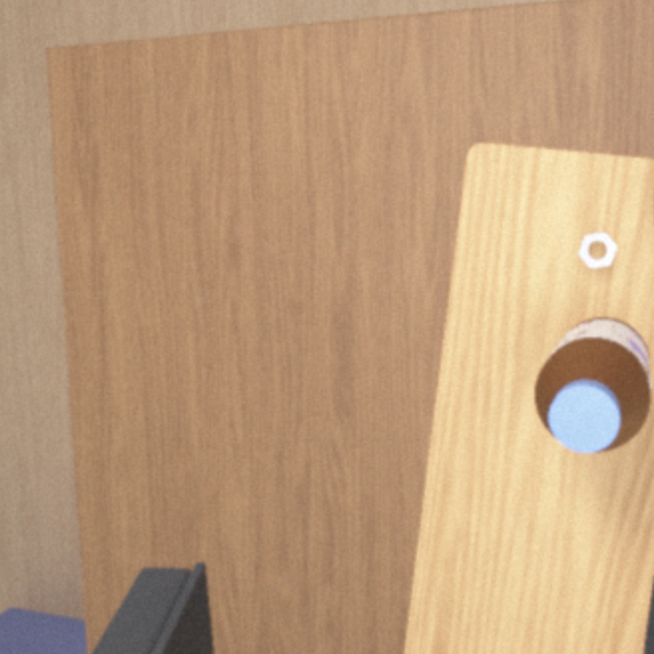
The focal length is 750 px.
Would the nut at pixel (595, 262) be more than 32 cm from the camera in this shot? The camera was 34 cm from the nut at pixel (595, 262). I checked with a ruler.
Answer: Yep.
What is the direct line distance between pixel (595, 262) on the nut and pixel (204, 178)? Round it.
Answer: ~22 cm.
